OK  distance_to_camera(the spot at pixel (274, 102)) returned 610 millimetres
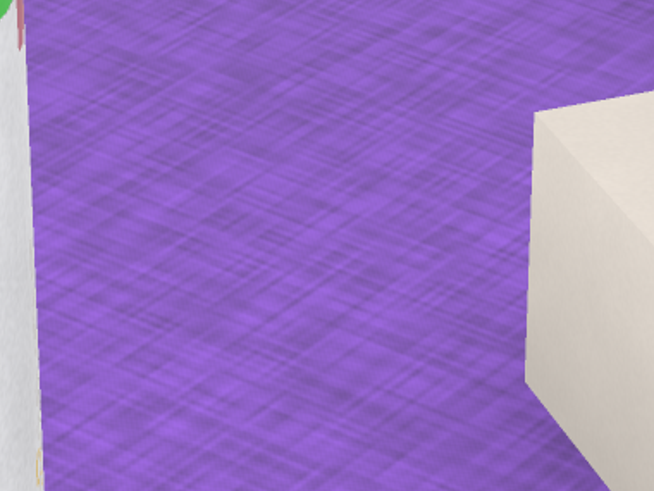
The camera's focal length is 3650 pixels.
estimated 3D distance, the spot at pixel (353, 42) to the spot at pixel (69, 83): 50 millimetres
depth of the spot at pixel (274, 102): 610 millimetres
